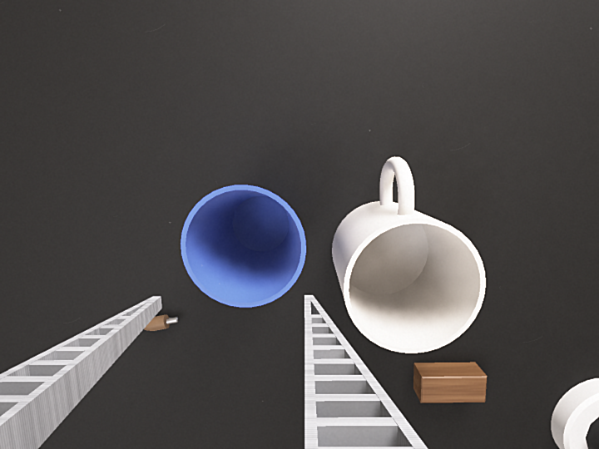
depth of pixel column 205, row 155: 31 cm
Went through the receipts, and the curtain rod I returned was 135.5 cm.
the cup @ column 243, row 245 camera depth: 31.7 cm
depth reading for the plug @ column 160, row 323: 32.3 cm
